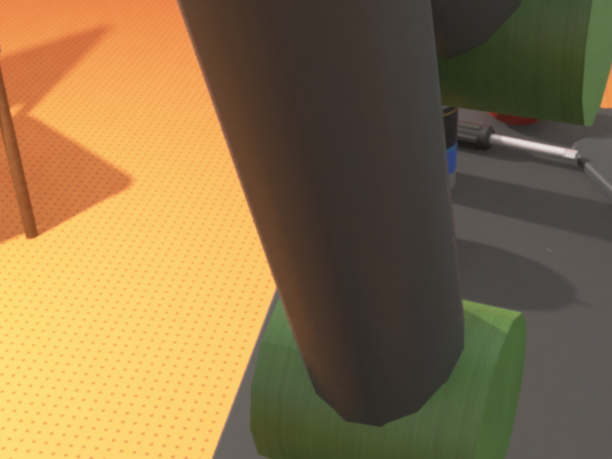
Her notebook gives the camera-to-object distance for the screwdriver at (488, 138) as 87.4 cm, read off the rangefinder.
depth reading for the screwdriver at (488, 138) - 87.4 cm
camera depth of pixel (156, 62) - 309.9 cm
